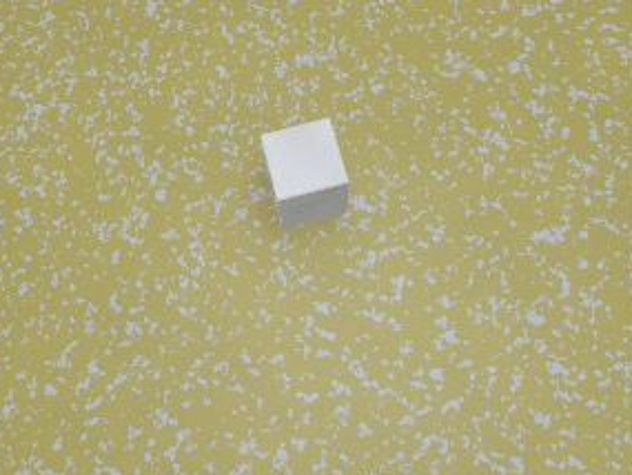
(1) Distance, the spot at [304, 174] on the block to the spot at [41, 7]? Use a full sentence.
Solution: A straight line from the spot at [304, 174] on the block to the spot at [41, 7] would be 22.2 centimeters long.
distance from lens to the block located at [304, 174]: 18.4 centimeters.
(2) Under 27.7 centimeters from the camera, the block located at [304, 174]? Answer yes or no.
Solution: yes
